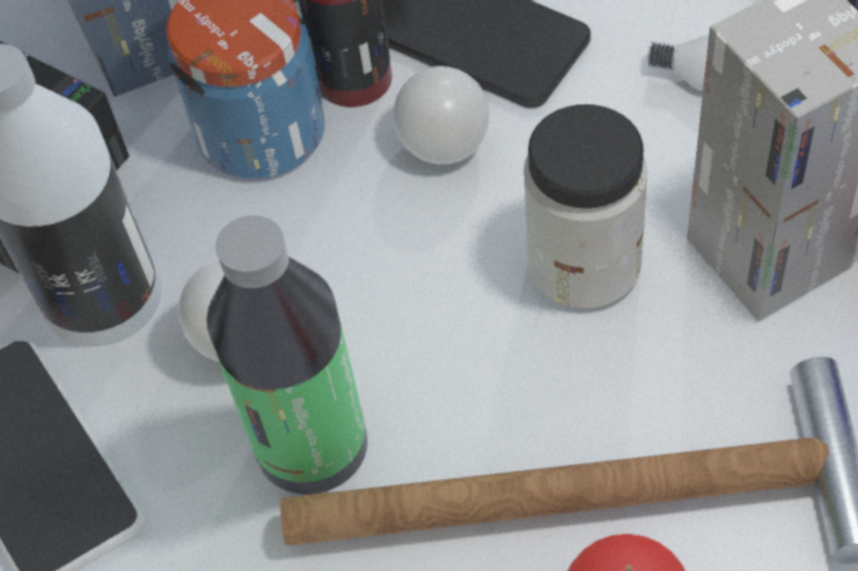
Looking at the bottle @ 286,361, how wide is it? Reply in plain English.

Just about 5.8 cm.

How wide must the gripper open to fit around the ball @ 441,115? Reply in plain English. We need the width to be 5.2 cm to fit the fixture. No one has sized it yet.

Approximately 5.5 cm.

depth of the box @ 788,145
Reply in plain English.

That's 75.3 cm.

